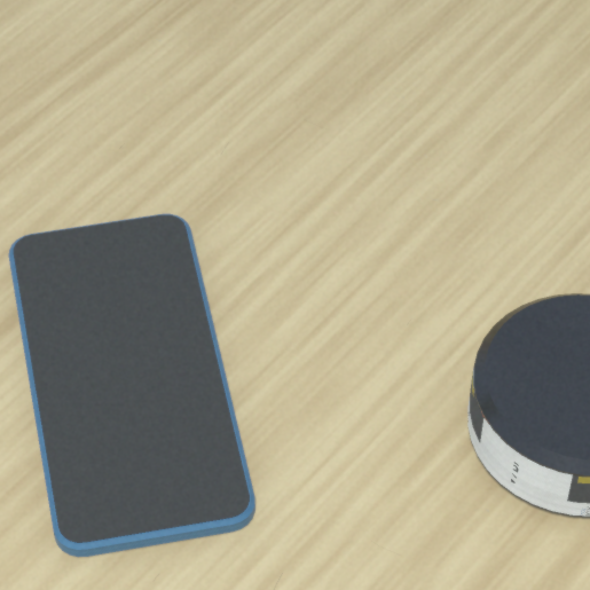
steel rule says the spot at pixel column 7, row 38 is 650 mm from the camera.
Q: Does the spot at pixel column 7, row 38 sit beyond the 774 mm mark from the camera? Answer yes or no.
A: no
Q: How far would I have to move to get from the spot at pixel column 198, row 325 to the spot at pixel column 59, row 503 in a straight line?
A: 71 mm
